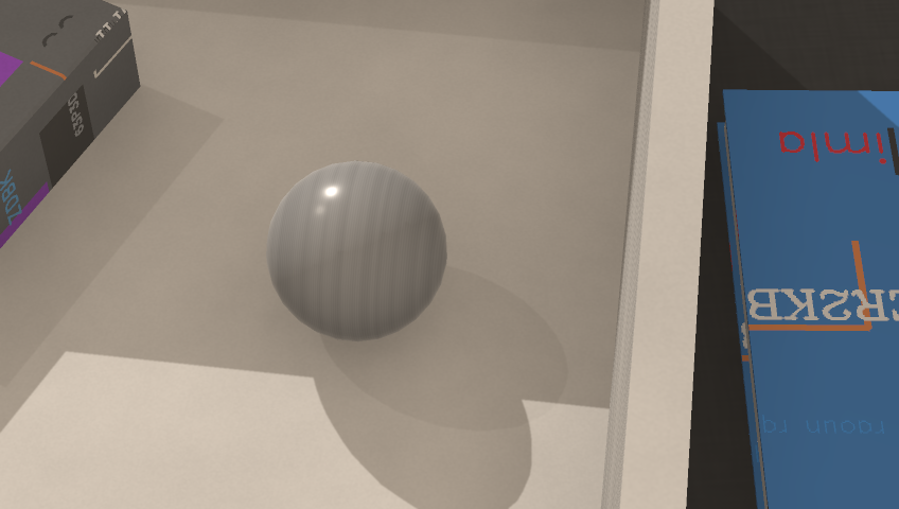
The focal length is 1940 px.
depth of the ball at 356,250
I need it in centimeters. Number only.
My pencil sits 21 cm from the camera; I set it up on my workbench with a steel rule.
40.9
